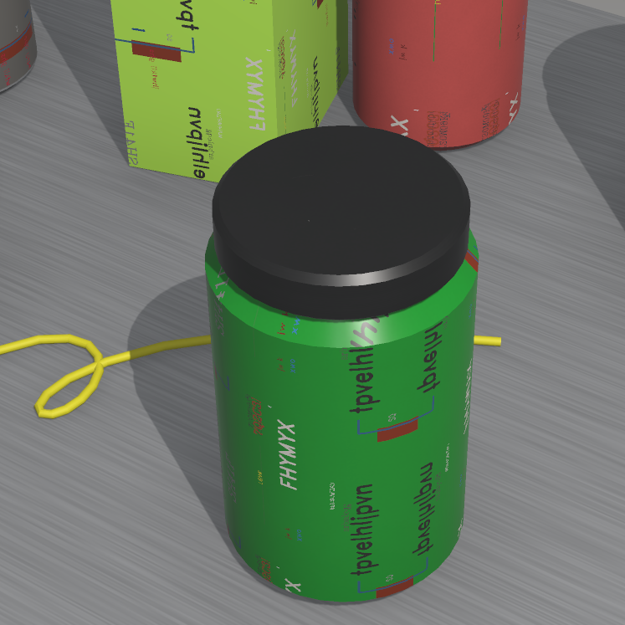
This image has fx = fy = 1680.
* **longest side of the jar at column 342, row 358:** 0.139m
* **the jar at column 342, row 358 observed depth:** 0.429m
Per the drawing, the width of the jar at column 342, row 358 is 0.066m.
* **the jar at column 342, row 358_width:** 0.066m
